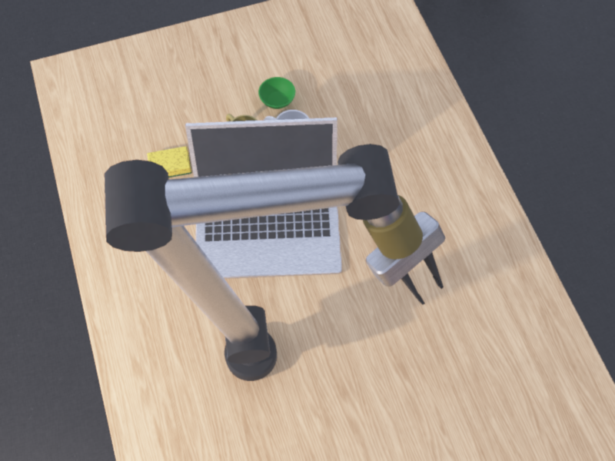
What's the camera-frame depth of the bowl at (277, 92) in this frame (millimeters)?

1761

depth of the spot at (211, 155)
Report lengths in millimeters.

1558

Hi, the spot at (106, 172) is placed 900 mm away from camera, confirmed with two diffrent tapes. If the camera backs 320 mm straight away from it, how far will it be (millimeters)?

1220

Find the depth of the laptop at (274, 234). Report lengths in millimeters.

1591

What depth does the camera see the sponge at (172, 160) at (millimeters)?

1655

